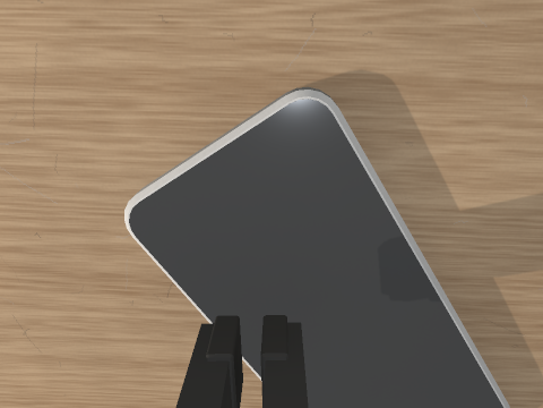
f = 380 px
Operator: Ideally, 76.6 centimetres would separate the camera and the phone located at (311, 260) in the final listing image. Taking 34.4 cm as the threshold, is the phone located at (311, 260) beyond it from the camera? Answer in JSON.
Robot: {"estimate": false}
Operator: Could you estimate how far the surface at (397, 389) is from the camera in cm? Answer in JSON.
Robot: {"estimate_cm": 12.9}
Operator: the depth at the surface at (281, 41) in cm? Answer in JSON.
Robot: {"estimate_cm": 9.4}
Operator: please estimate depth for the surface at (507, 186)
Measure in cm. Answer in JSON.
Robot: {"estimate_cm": 10.7}
